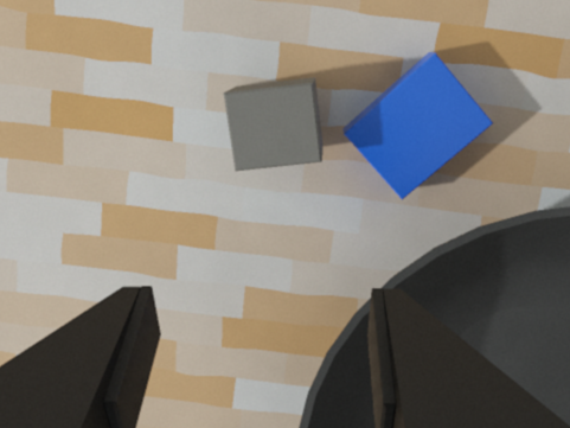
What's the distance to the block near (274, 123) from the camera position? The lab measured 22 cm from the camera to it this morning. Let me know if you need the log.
I'll go with the given 22 cm.

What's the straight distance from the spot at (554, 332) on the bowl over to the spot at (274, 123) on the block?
14.9 cm

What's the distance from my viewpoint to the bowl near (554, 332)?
The camera is 26.4 cm from the bowl near (554, 332).

